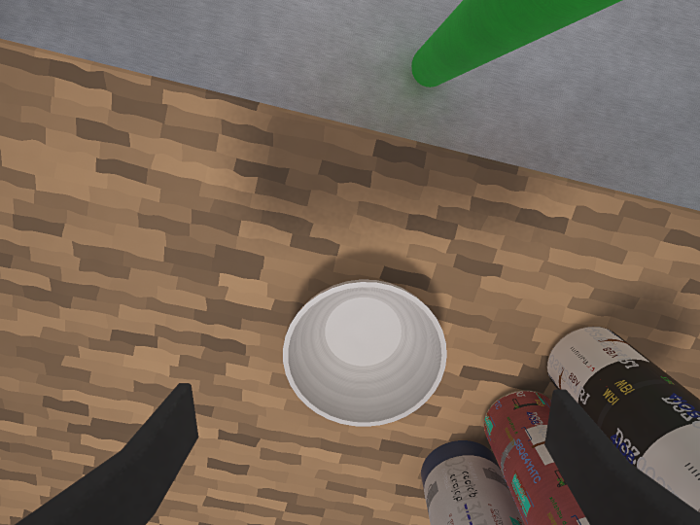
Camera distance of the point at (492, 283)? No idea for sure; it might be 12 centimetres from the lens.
roughly 27.3 centimetres
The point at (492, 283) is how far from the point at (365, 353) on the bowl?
roughly 9.6 centimetres
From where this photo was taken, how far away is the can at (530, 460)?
roughly 24.2 centimetres
